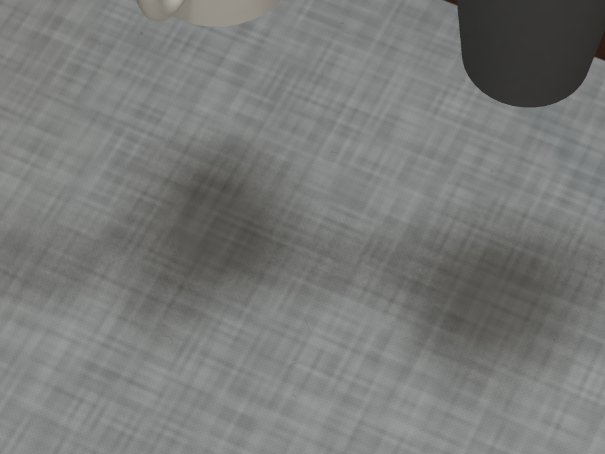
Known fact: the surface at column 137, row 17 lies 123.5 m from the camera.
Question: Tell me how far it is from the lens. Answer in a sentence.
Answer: 123.5 m can't be right. It looks like about 123.5 centimeters.

